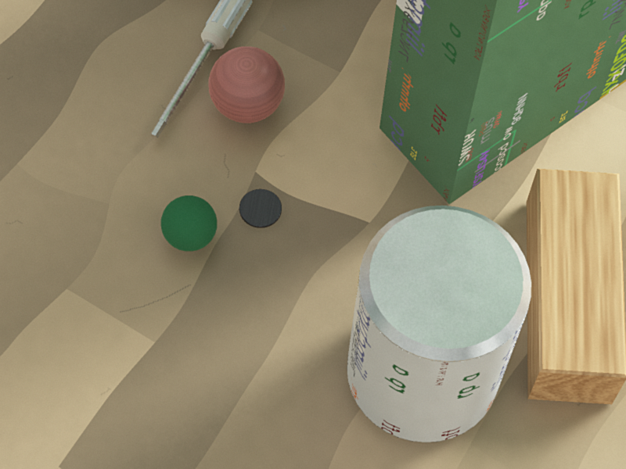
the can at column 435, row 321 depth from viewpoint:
26 in
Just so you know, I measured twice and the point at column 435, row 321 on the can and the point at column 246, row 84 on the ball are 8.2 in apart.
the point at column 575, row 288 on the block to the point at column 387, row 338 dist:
5.4 in
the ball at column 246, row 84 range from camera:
33.2 in
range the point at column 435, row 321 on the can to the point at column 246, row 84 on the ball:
8.2 in
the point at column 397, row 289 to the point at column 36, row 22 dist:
12.5 in
